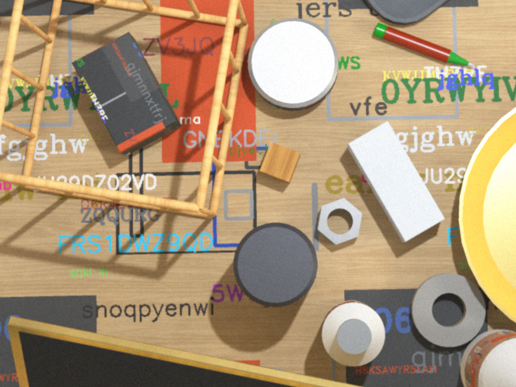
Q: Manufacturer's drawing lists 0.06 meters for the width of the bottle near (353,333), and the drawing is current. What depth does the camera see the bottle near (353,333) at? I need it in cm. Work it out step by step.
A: Actual span ≈ 6.0 cm (from the question)
Edges: (322, 333), (384, 333)
Apparent span = 384 - 322 = 62 px
Focal length ≈ 1410 px
Depth = focal length * actual span / apparent span = 1410 * 6.0 / 62 = 136.5 cm
